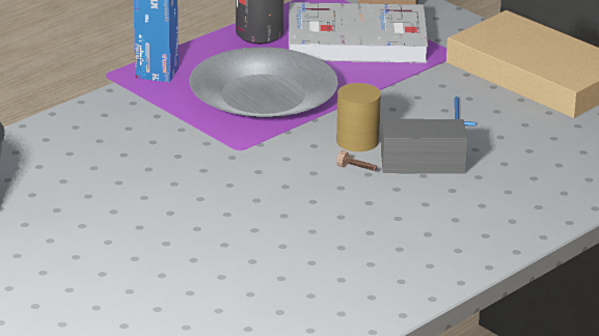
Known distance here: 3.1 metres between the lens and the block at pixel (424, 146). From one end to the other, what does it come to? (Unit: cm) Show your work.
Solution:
Distance = 310.0 cm (your figure)
Endpoints: (381, 145), (466, 146)
Size in pixels = √((466 − 381)² + (146 − 145)²) = 85 px
Focal length ≈ 2100 px
Physical size = distance × size in pixels / focal length = 310.0 × 85 / 2100 = 12.5 cm
